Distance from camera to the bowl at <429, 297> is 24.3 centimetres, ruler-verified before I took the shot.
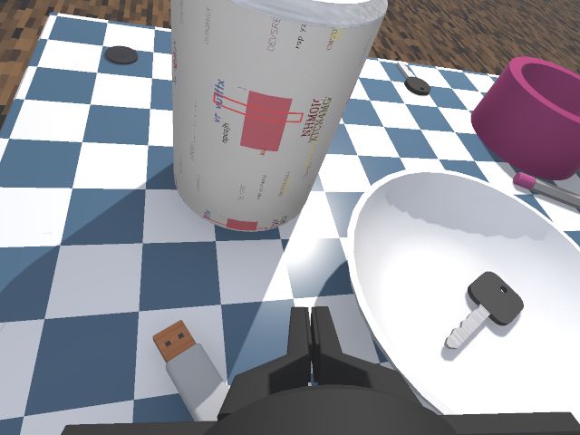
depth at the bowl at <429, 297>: 24.3 centimetres
